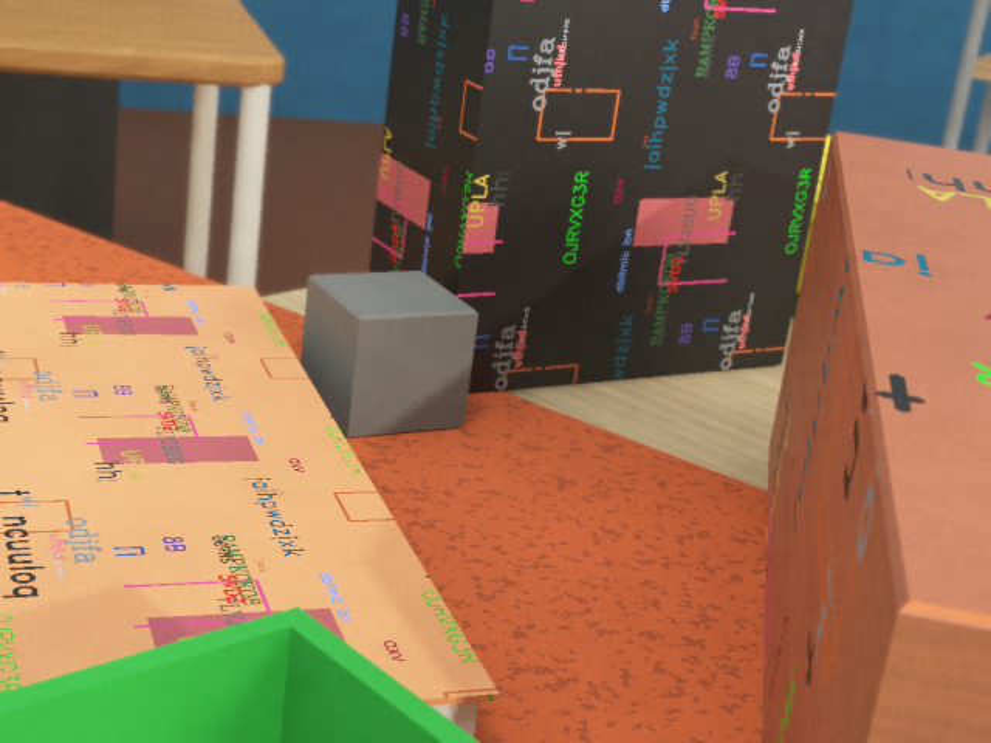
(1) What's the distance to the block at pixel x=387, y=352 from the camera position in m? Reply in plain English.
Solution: The range from the camera to the block at pixel x=387, y=352 is 0.305 m.
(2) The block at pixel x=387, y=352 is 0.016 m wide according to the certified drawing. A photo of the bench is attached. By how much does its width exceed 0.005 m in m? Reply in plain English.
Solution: Going by the figure you gave, it's 0.011 m.
